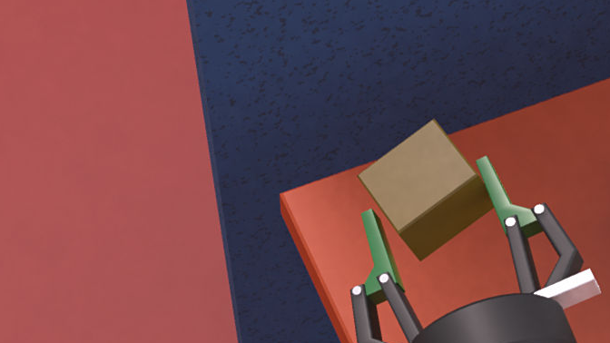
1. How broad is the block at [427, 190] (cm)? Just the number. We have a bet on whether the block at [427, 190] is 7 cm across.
4.8
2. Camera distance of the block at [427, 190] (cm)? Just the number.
62.9
